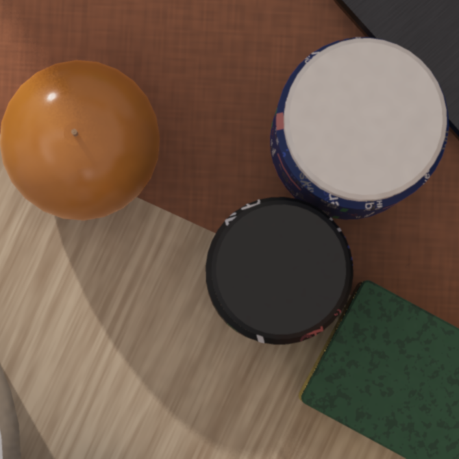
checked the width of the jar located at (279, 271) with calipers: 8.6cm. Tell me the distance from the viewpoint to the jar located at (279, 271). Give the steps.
Actual size ≈ 8.6 cm, as given
Edge pixels: (206, 270), (352, 270)
Size in the image = 352 - 206 = 146 px
Focal length ≈ 2080 px
Depth = focal length · actual size / size in the image = 2080 · 8.6 / 146 = 122.5 cm
